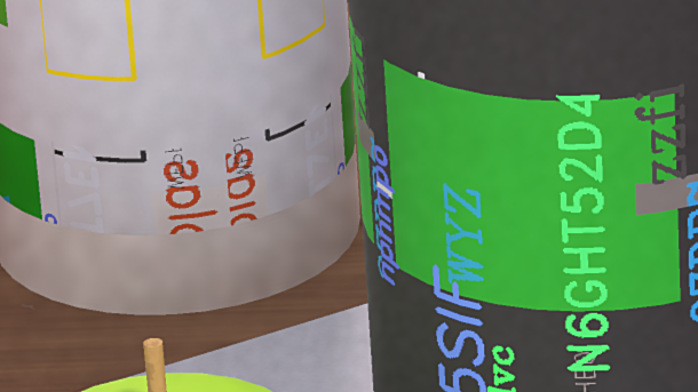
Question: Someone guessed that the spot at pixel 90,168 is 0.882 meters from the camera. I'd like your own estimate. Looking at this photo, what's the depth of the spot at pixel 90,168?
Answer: Roughly 0.766 meters

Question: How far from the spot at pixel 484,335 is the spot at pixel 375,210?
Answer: Roughly 0.025 meters

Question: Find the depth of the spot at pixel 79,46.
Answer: Roughly 0.756 meters

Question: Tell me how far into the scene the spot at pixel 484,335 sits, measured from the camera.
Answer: Roughly 0.638 meters

